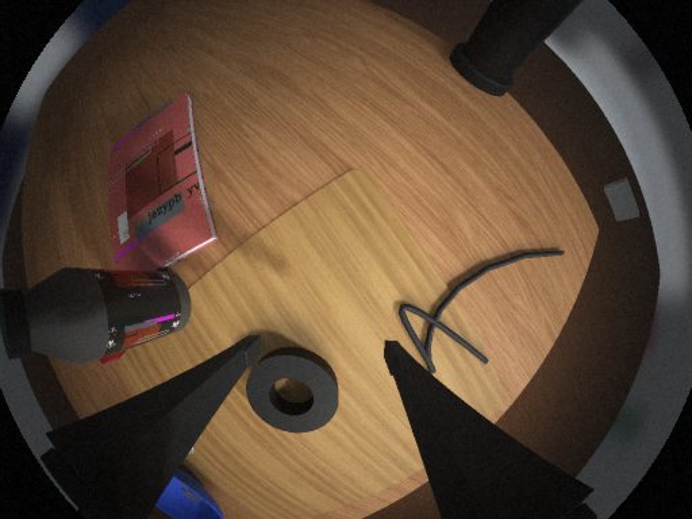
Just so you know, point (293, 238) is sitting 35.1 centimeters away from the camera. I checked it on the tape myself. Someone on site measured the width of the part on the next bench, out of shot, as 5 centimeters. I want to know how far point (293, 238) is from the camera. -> 35.1 centimeters
